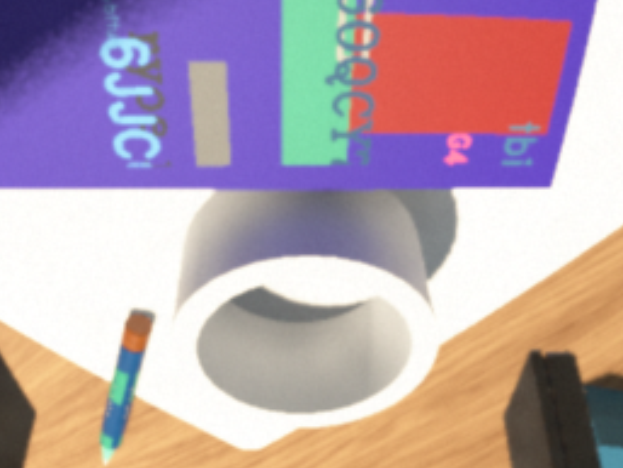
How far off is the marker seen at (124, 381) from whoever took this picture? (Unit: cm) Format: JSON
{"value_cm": 31.8}
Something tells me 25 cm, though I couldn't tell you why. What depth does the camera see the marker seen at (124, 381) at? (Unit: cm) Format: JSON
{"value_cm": 31.8}
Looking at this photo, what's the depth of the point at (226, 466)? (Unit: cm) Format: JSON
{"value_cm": 39.5}
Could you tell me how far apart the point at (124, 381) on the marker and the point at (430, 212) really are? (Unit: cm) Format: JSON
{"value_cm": 15.6}
